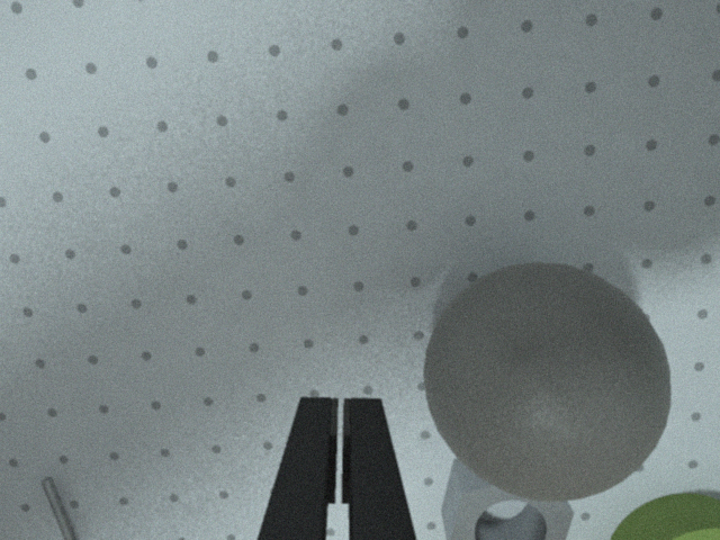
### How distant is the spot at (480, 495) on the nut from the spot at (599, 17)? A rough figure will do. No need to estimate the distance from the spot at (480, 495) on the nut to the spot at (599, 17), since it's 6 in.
6 in

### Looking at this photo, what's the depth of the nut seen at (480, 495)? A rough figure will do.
approximately 7 in

